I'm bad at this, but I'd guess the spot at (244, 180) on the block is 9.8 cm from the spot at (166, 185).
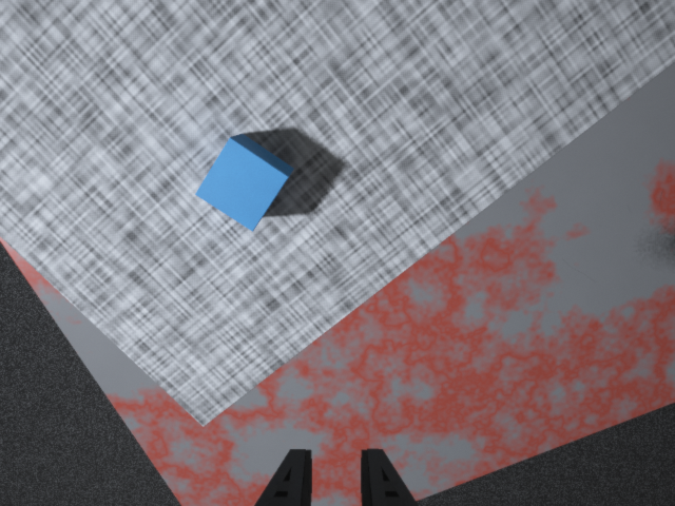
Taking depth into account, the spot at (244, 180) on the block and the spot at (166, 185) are 7.4 cm apart.
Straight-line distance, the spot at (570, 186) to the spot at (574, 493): 130 cm.
